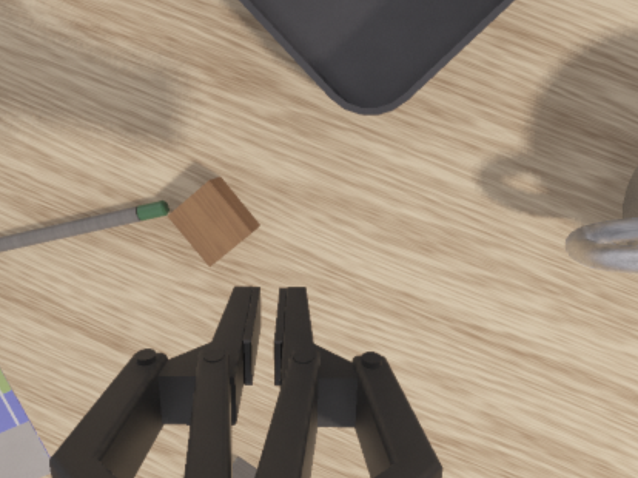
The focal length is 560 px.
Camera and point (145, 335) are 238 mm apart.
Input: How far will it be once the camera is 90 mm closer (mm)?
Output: That would be 148 mm.
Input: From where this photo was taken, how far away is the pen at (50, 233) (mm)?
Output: The distance between the lens and the pen at (50, 233) is 226 mm.
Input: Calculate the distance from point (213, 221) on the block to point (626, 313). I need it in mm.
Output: Taking depth into account, point (213, 221) on the block and point (626, 313) are 157 mm apart.
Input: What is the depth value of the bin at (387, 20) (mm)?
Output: The distance from the camera to the bin at (387, 20) is 199 mm.
